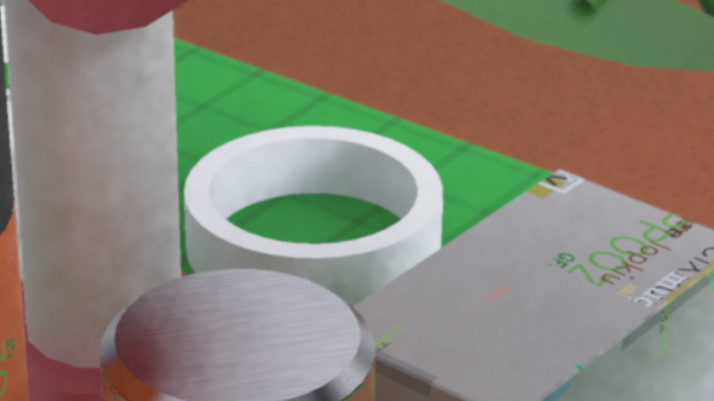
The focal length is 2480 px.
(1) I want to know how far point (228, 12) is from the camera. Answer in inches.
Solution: 99.6
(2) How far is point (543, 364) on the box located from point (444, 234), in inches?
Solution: 7.6
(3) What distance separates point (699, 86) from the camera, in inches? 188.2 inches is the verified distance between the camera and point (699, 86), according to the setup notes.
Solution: 188.2
